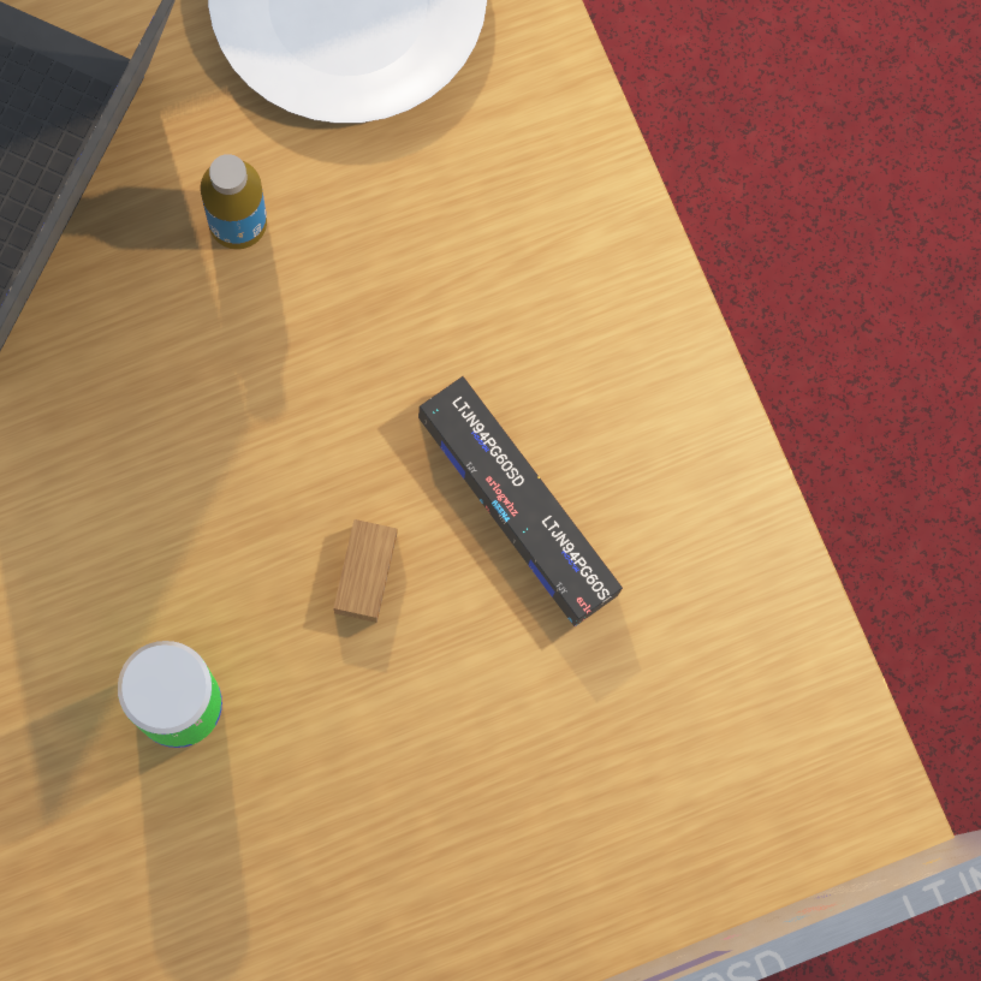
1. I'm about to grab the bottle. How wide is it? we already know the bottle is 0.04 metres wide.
0.04 metres
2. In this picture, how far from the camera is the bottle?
1.31 metres
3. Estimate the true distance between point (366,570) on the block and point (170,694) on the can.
0.17 metres
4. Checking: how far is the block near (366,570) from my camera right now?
1.32 metres
